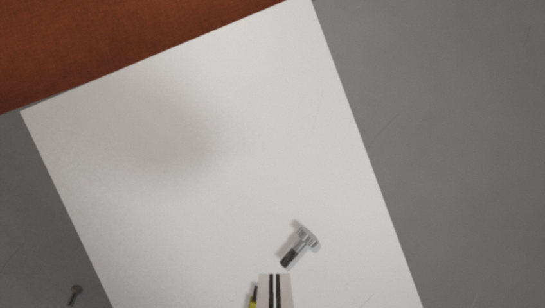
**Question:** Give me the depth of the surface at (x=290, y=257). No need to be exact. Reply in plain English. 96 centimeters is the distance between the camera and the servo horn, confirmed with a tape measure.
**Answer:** Around 24 centimeters.

